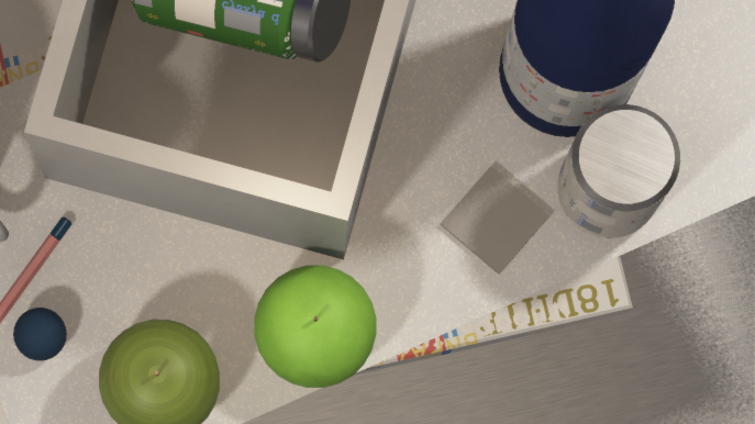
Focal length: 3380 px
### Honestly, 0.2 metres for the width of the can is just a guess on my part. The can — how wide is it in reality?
approx. 0.06 metres

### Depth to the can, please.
approx. 2.05 metres

